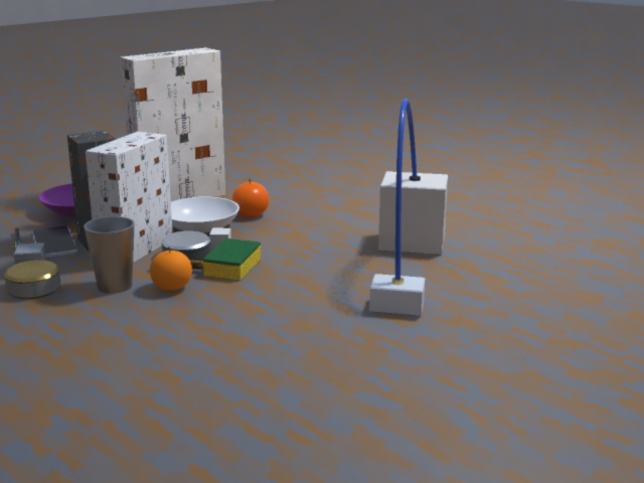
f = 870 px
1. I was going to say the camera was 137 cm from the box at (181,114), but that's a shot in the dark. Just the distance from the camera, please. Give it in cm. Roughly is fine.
Looks like 173 cm.
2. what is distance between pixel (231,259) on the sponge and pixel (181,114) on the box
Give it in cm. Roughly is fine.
They're about 44 cm apart.
